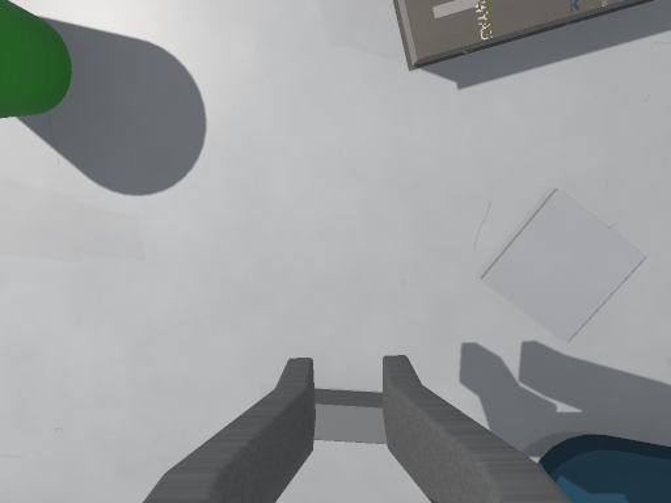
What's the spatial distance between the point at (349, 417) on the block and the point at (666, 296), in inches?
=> 6.7 inches.
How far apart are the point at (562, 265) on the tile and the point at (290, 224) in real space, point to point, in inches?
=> 5.3 inches.
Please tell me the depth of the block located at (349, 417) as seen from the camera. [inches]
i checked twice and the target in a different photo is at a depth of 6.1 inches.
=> 9.9 inches.
